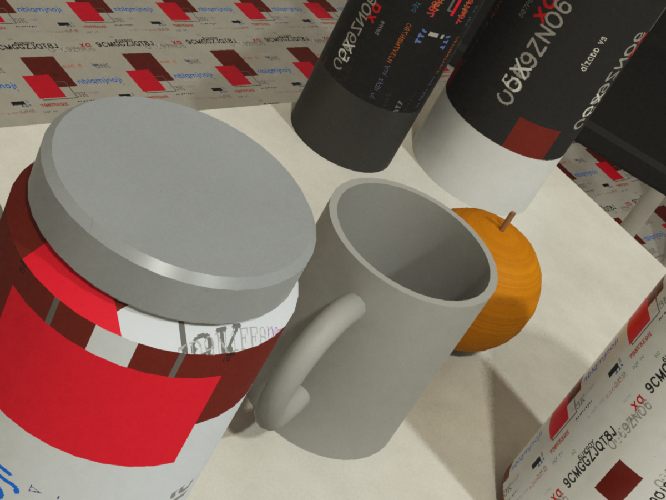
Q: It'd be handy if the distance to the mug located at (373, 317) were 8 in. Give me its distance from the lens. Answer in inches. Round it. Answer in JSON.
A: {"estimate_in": 15}
